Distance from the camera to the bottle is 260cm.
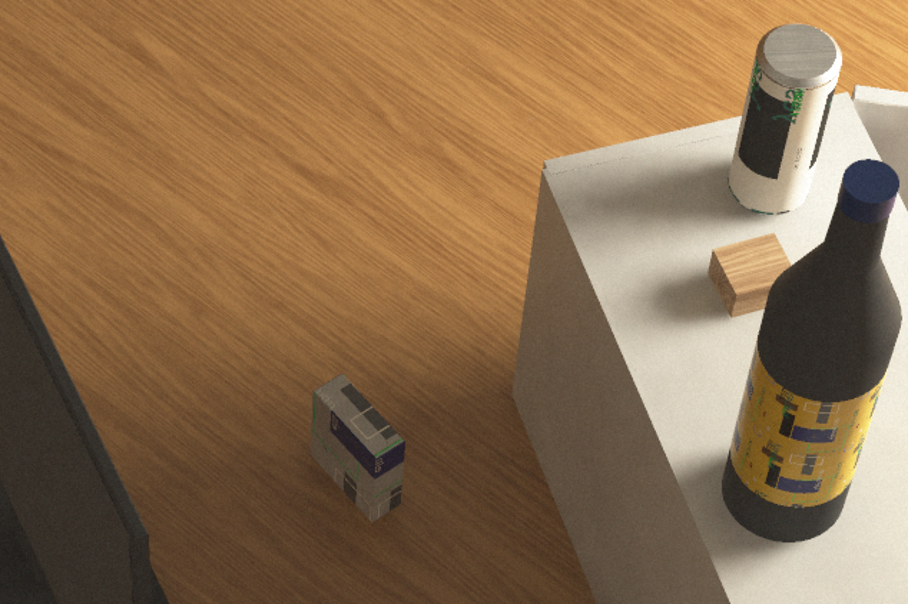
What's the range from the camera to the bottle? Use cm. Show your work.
Depth = 260.0 cm (from the question)
No estimate is needed, so the answer is 260.0 cm.
